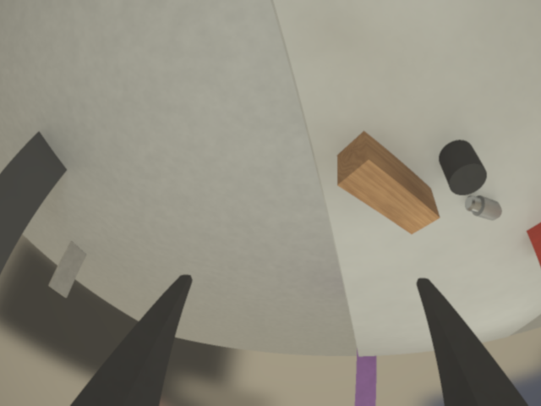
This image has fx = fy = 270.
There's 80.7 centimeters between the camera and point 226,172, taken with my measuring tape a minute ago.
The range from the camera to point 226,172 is 80.7 centimeters.
